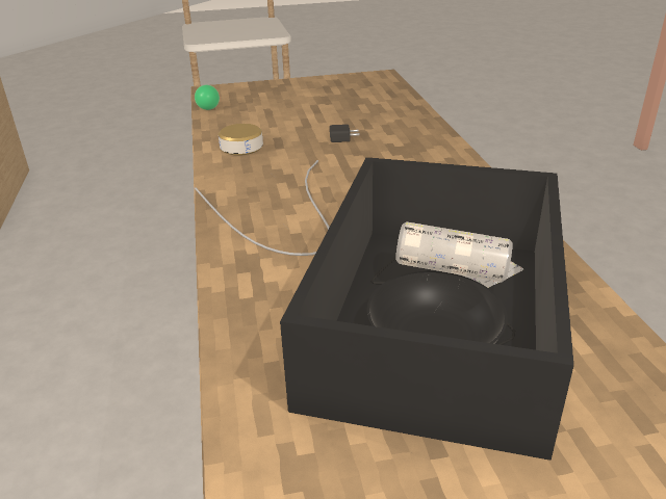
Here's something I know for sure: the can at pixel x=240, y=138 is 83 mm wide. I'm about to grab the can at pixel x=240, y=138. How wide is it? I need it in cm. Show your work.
Actual size ≈ 8.3 cm (given)
No estimate is needed, so the answer is 8.3 cm.
